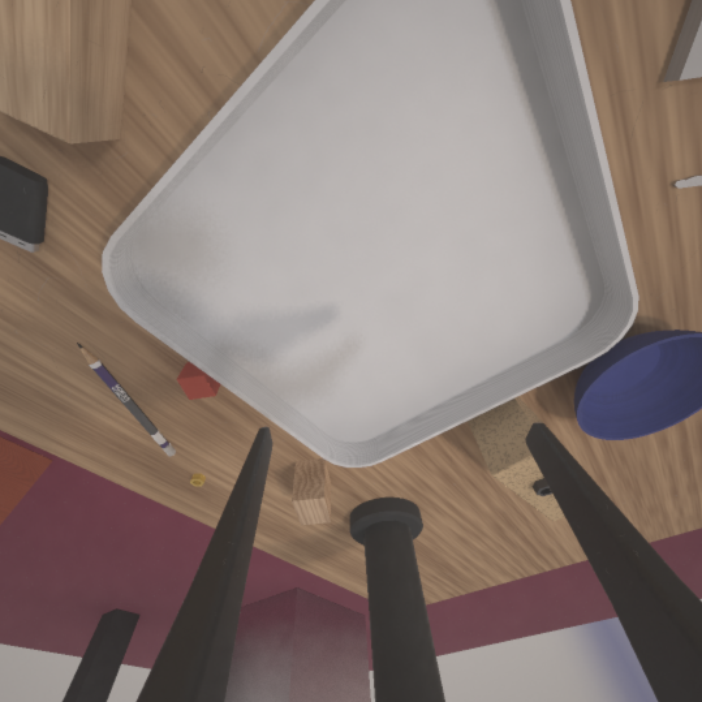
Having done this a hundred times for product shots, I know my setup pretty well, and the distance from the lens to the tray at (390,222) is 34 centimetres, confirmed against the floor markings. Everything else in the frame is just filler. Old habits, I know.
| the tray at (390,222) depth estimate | 34 centimetres |
